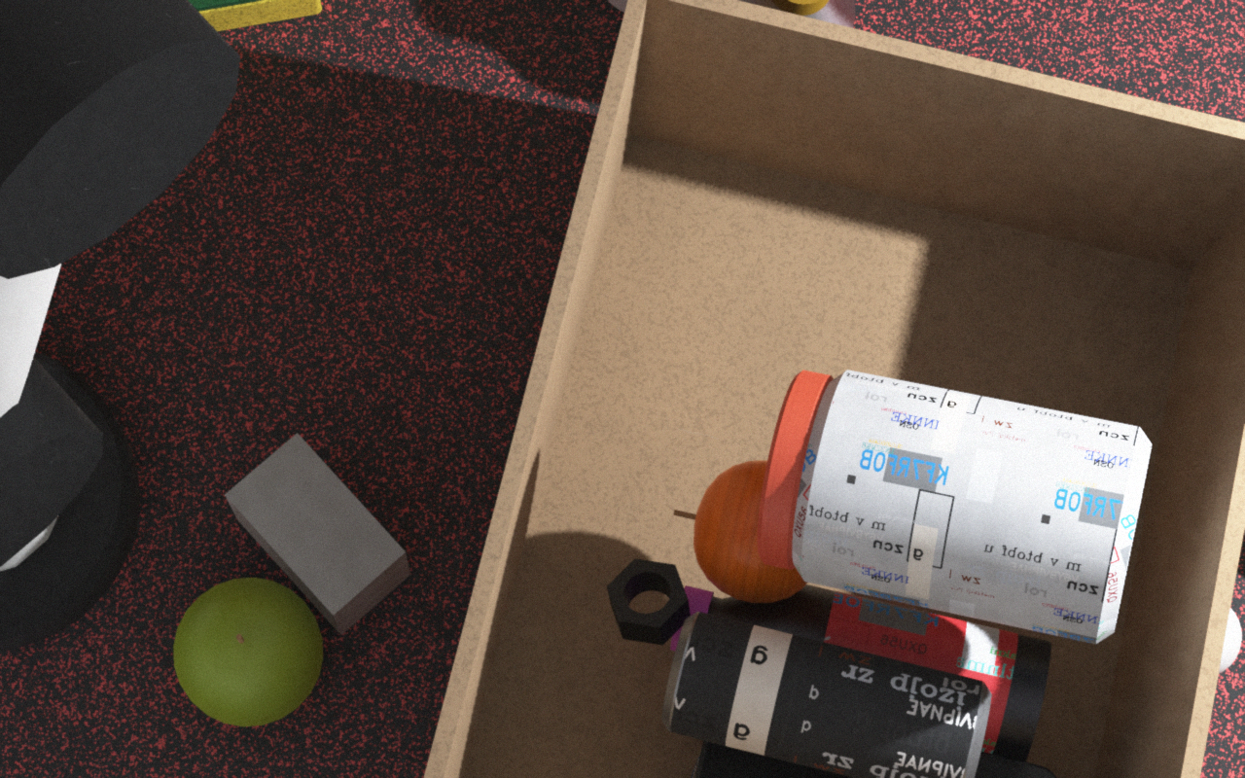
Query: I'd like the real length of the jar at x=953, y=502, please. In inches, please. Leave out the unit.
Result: 5.8
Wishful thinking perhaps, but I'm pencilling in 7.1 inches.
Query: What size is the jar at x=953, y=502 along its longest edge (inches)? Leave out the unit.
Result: 5.8
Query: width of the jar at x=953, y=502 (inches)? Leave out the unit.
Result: 3.5
